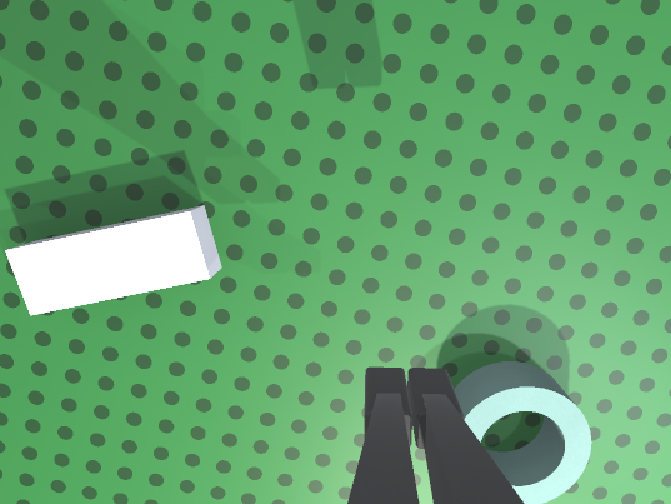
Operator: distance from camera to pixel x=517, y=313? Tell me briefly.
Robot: The camera is 17.1 centimetres from pixel x=517, y=313.
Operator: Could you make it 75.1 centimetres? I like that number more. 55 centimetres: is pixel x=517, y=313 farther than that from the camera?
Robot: no
